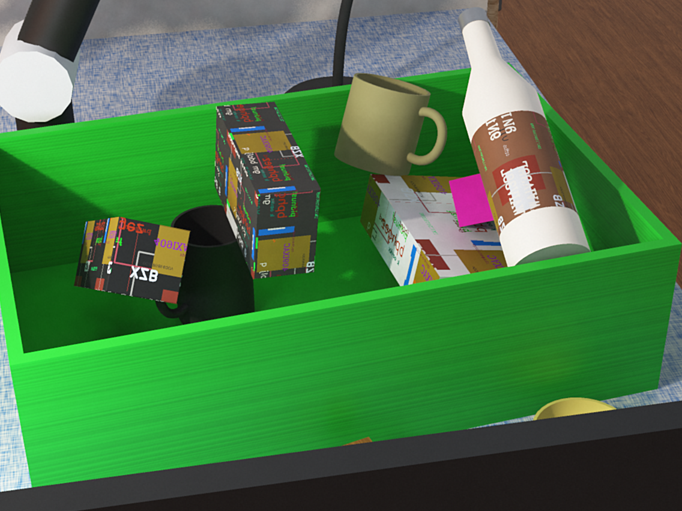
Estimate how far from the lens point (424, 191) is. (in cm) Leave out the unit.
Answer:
138.4
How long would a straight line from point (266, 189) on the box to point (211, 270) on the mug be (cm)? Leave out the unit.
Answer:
14.2
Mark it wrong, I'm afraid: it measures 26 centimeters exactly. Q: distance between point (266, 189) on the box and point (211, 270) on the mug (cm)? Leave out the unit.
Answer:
26
